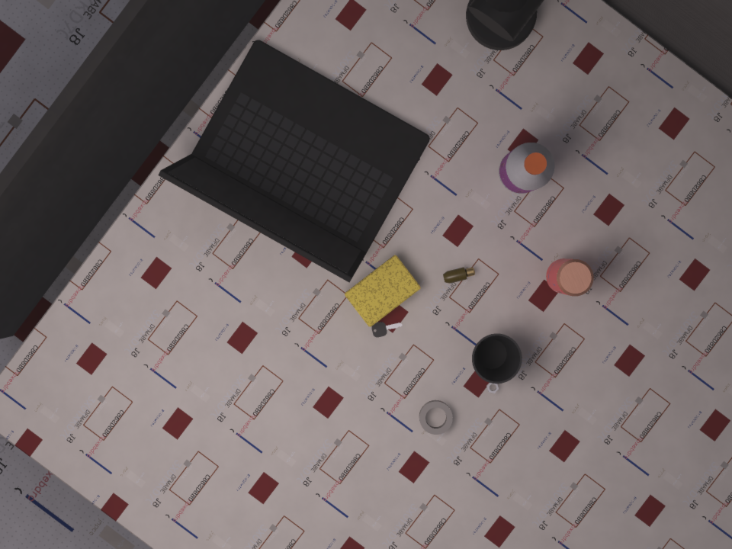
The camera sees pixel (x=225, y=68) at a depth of 2.9 meters.
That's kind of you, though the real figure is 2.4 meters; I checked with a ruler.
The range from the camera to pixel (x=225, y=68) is 2.4 meters.
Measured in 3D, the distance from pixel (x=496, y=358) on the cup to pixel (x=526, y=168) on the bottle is 0.3 meters.
